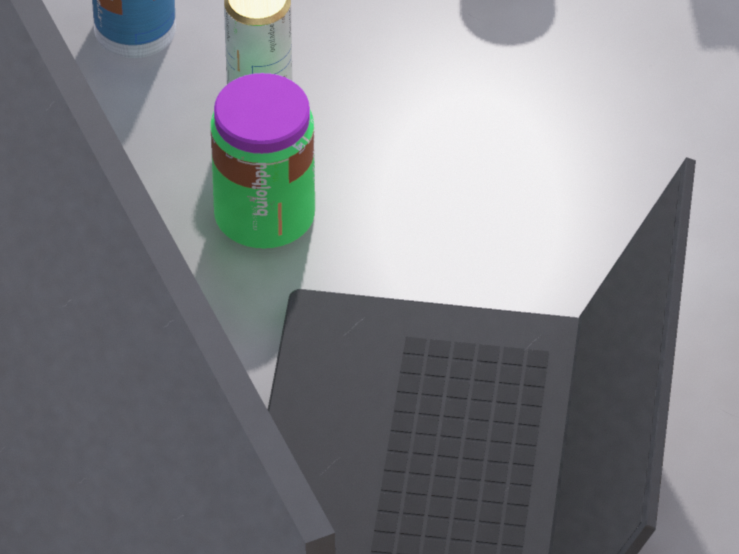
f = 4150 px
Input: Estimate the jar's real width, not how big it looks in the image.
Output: 0.08 m
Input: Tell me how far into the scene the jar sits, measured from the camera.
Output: 3.19 m
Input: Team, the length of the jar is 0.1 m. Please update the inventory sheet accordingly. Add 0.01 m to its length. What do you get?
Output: 0.11 m
